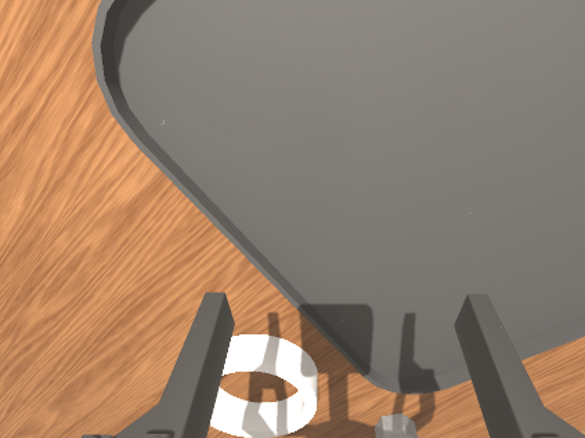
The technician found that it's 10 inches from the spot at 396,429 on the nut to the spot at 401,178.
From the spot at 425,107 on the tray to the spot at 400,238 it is 3.4 inches.
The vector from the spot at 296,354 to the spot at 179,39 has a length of 9.2 inches.
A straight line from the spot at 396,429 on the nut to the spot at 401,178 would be 10 inches long.
